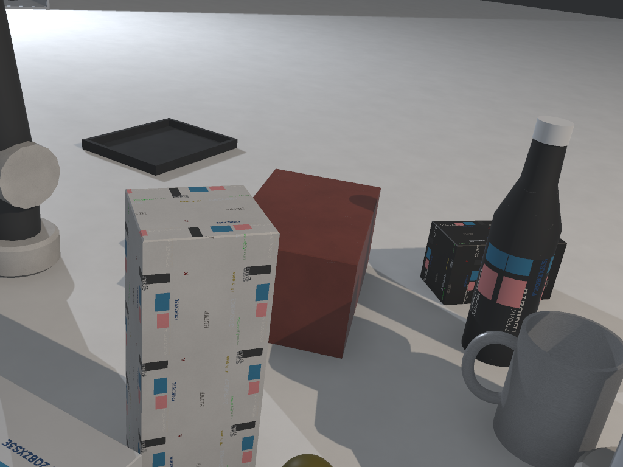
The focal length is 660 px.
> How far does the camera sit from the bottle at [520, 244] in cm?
56.8
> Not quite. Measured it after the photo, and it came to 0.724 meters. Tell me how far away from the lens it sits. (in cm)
72.4
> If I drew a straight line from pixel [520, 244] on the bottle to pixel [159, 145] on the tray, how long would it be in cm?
85.9
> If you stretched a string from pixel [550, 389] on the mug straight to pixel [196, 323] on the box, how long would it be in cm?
34.4
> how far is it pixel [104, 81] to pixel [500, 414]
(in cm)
148.6
